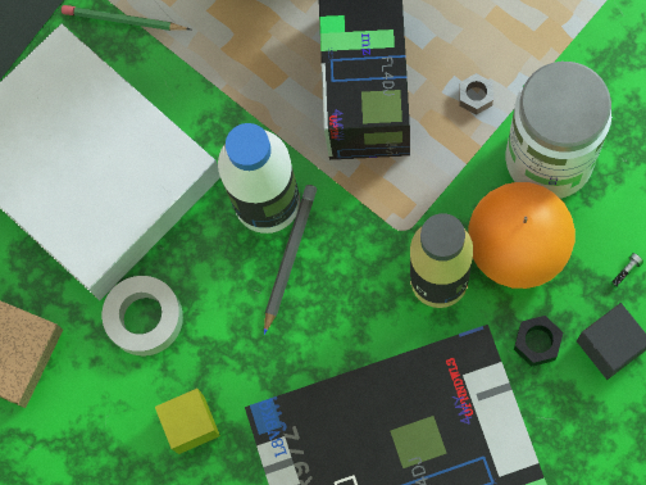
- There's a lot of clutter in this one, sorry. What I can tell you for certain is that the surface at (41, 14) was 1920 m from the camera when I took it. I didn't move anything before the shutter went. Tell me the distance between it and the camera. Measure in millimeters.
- About 1920 mm, going by the photo. Is 1920 m a typo?
